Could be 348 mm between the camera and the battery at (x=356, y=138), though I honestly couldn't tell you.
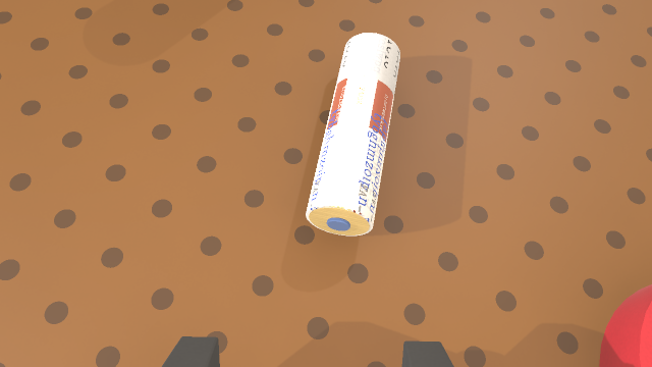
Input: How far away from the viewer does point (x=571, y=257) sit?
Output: Roughly 164 mm
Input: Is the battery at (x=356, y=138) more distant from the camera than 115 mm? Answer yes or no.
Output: Yes
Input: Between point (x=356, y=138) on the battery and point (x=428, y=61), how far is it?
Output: Roughly 65 mm
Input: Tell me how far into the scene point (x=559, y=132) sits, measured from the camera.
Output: Roughly 187 mm
